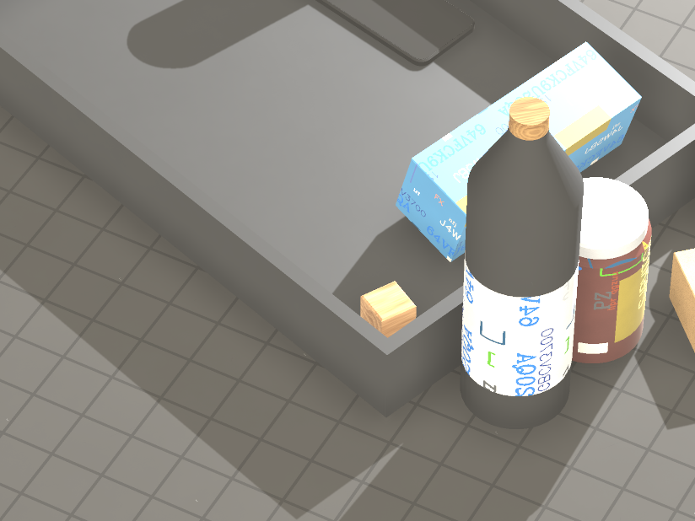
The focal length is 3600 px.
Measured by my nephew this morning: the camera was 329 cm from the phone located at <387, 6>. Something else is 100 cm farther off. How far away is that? 429 cm.
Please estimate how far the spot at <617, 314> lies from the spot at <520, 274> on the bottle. 17 cm.
